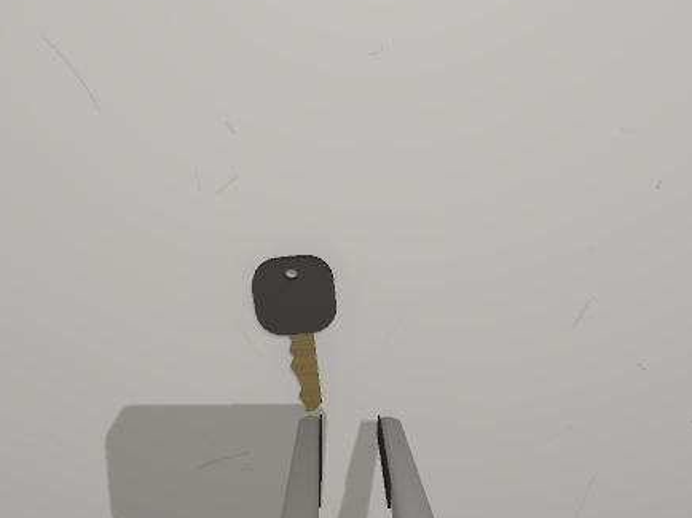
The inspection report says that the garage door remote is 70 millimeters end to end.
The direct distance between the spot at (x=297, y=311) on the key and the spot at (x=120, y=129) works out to 74 millimeters.
